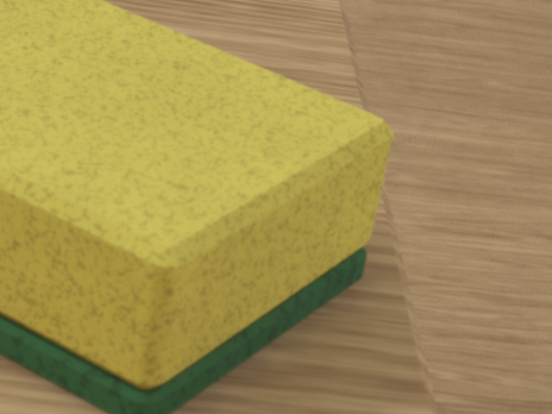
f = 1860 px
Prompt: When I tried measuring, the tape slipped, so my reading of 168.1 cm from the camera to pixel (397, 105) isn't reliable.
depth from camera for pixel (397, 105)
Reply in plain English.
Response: The depth is 213.3 cm.

